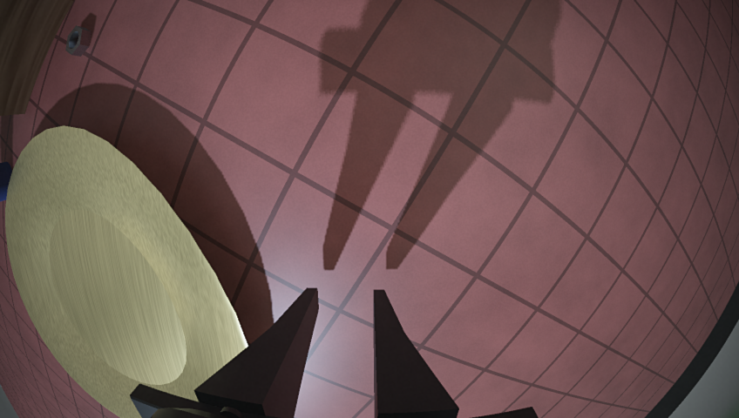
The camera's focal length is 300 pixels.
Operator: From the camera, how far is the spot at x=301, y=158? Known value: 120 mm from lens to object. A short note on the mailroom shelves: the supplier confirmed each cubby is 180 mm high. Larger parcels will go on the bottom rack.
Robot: 120 mm
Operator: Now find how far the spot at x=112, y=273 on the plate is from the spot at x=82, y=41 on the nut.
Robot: 134 mm
